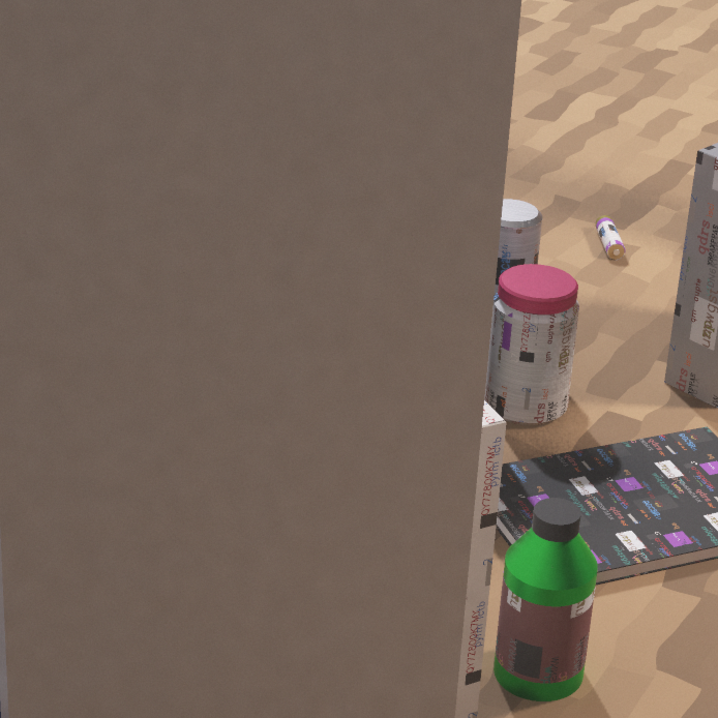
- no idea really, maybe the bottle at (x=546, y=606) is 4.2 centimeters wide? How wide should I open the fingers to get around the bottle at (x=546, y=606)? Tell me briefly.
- 5.8 centimeters or so.
